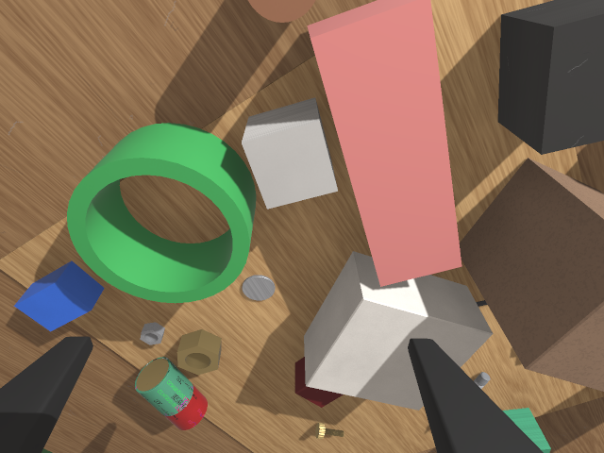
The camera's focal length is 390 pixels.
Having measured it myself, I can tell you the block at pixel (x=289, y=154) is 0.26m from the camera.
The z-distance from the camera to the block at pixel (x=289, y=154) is 0.26m.
